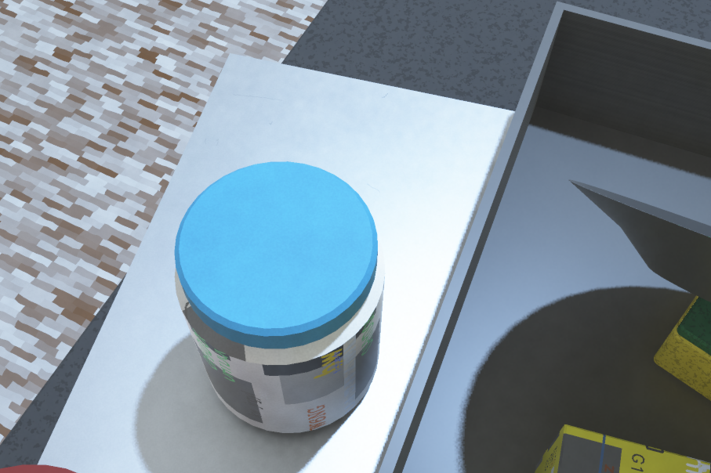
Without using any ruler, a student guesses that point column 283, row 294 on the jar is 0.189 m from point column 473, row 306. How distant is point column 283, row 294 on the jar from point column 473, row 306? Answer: 0.138 m.
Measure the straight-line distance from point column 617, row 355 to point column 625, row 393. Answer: 0.019 m.
